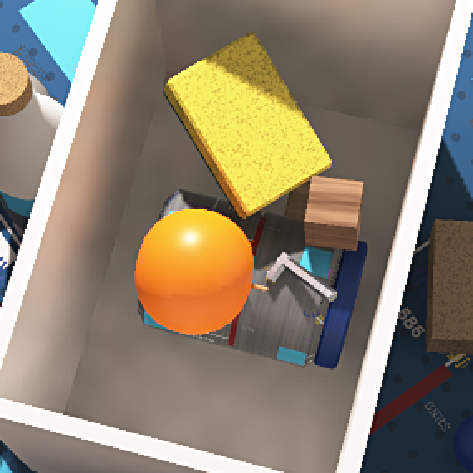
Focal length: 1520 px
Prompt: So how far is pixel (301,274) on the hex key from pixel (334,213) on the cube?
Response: 4.2 centimetres

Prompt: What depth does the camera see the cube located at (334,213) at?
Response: 88.5 centimetres

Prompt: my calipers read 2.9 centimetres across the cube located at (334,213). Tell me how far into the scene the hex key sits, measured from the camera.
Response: 83.9 centimetres

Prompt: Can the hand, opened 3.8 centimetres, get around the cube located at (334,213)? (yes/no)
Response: yes

